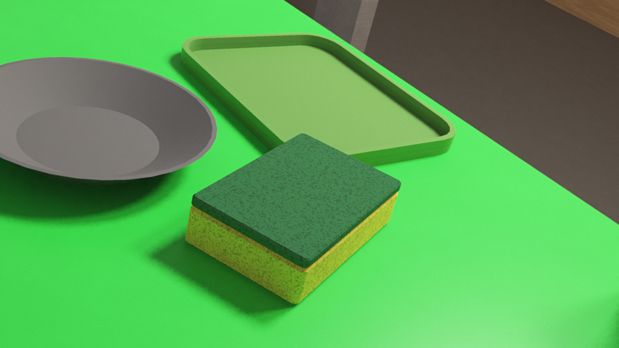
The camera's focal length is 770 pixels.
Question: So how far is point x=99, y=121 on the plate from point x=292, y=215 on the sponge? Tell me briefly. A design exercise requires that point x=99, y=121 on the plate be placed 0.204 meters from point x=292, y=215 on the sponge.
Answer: Roughly 0.161 meters in a straight line.

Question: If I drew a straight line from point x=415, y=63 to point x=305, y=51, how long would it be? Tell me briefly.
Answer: Looks like 1.871 meters.

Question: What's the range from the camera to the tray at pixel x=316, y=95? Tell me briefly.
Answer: 0.591 meters or so.

